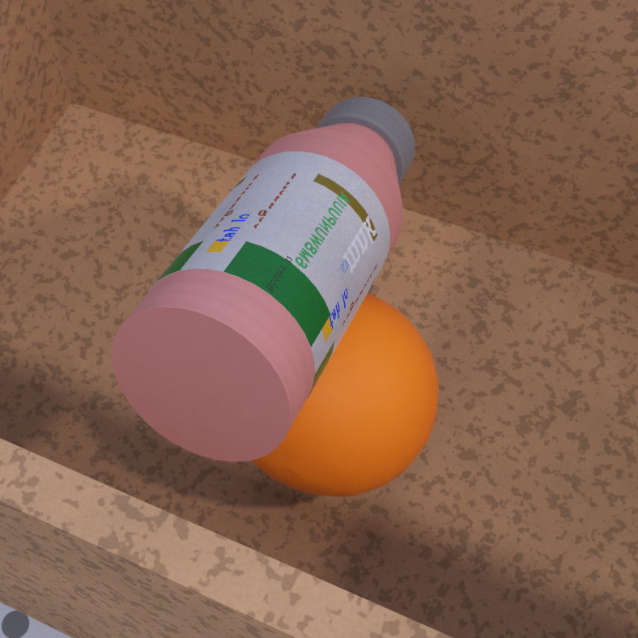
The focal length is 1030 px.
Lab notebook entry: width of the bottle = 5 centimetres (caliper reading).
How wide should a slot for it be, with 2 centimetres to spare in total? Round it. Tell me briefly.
That would be 7 centimetres.
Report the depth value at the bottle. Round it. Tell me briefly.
27 centimetres from the camera.
